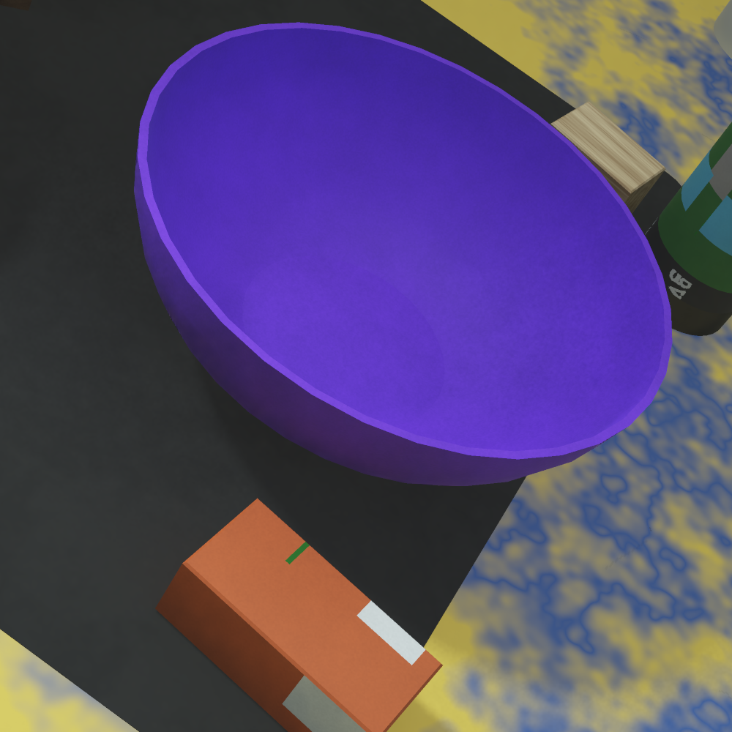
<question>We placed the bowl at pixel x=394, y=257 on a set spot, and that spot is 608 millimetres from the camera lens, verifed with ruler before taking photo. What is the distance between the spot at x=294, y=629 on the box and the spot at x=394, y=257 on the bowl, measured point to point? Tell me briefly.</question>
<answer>I get 200 millimetres.</answer>
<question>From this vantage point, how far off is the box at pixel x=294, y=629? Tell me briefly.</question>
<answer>That's 451 millimetres.</answer>
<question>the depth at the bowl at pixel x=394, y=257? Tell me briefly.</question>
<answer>The camera is 608 millimetres from the bowl at pixel x=394, y=257.</answer>
